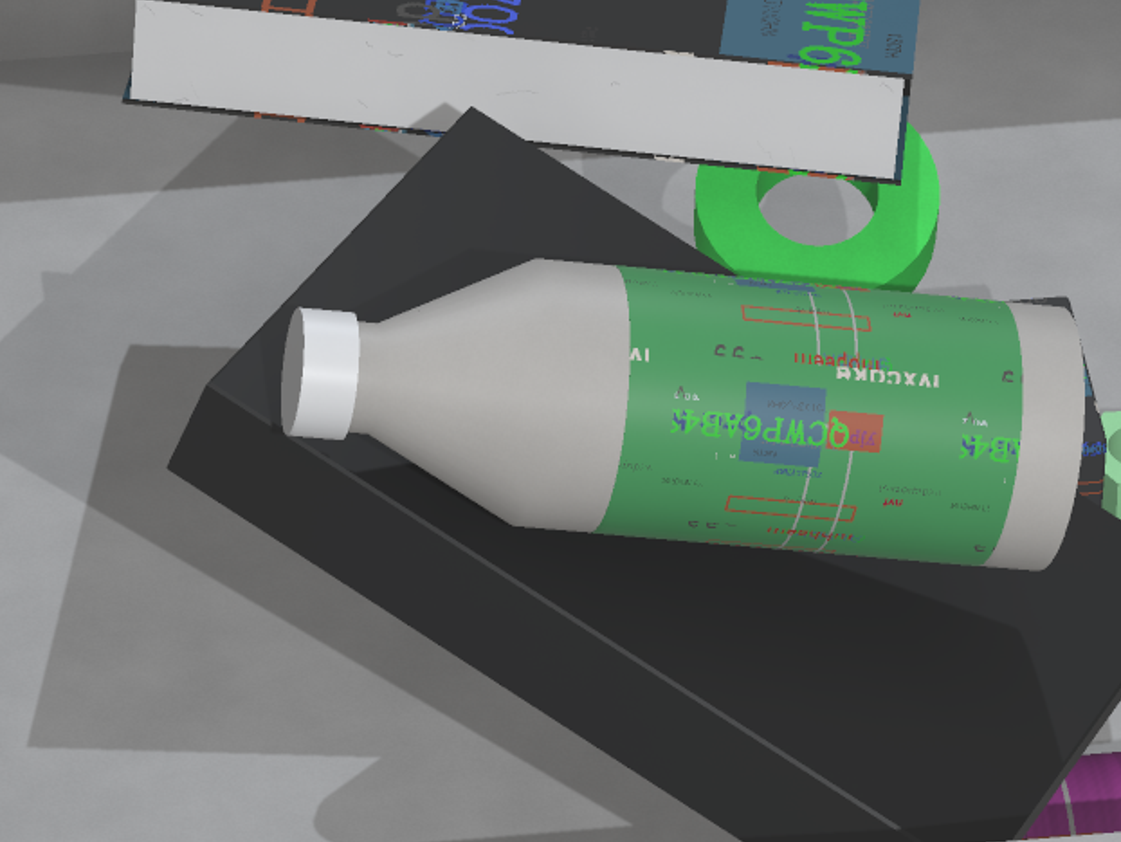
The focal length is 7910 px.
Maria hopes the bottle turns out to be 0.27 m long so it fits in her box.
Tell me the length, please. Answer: 0.19 m
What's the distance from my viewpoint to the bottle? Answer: 1.84 m
